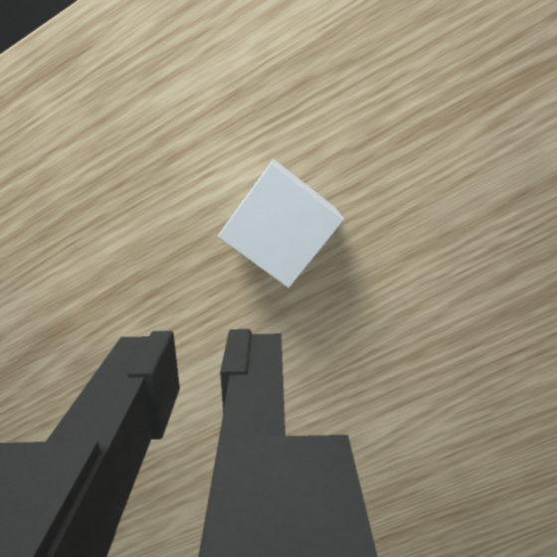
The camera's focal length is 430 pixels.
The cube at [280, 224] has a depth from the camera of 222 millimetres.
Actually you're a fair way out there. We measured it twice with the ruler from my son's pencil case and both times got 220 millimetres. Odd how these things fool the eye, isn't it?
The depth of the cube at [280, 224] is 220 millimetres.
